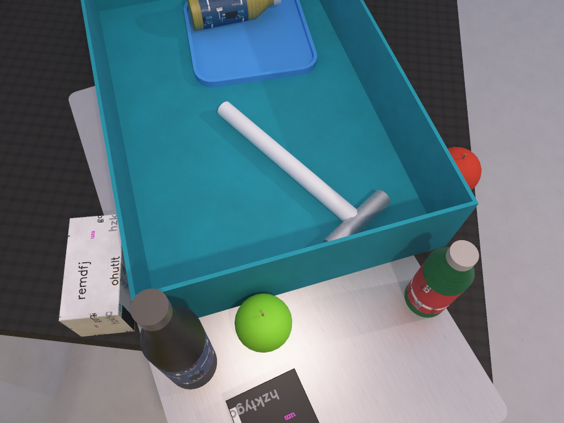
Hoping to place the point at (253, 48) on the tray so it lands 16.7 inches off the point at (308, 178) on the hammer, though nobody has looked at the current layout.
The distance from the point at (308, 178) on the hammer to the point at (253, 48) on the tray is 11.3 inches.
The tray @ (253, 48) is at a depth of 32.5 inches.
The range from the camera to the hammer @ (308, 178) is 26.7 inches.
